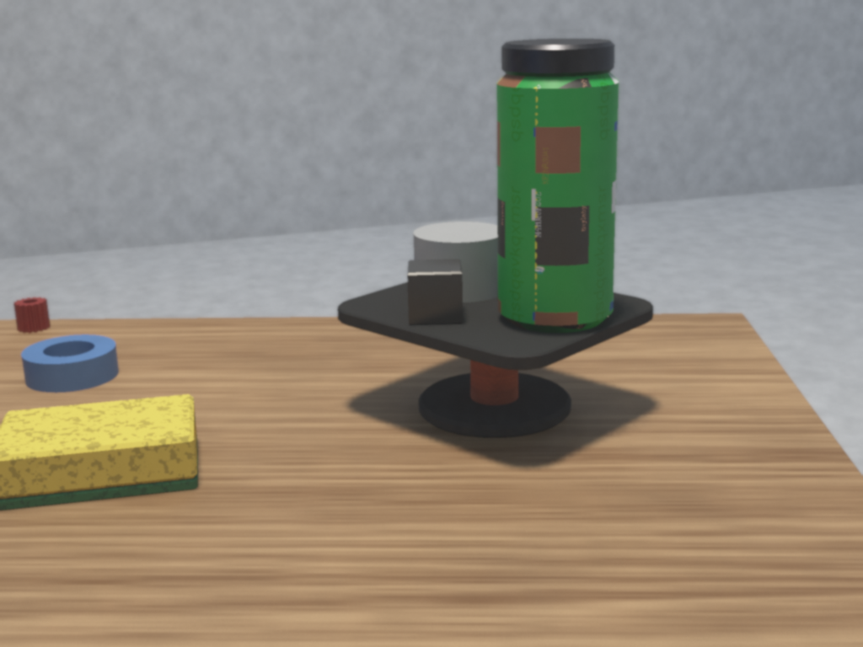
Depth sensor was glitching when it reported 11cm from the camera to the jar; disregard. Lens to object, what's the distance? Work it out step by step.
Physical size ≈ 6.0 cm
Edge pixels: (497, 185), (615, 185)
Size in pixels = 615 - 497 = 118 px
Focal length ≈ 1120 px
Depth = focal length * physical size / size in pixels = 1120 * 6.0 / 118 = 56.9 cm
